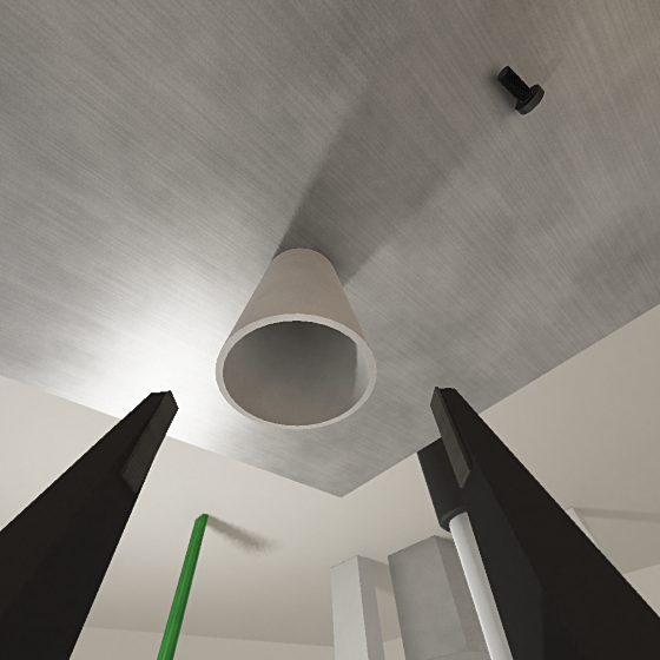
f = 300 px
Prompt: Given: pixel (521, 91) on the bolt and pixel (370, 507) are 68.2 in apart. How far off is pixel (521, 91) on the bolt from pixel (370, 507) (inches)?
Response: 68.2 in.

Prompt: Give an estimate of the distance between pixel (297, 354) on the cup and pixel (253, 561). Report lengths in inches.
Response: 89.8 in.

